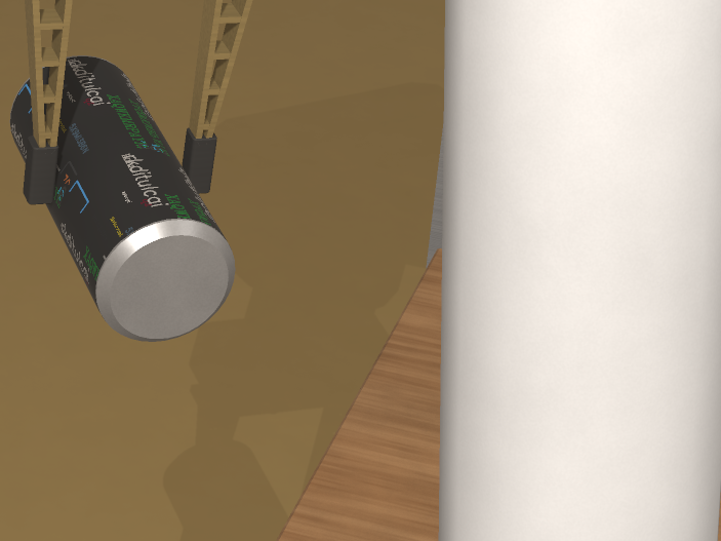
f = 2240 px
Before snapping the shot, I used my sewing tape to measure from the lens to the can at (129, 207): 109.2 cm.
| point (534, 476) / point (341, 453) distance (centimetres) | 85.2 |
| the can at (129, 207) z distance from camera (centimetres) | 109.2 |
